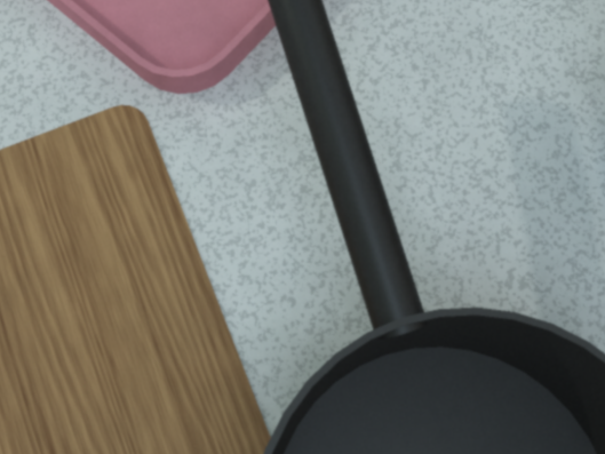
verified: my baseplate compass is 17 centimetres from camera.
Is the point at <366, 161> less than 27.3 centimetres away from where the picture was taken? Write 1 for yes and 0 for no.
0

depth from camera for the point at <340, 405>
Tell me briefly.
About 42.9 centimetres from the camera.

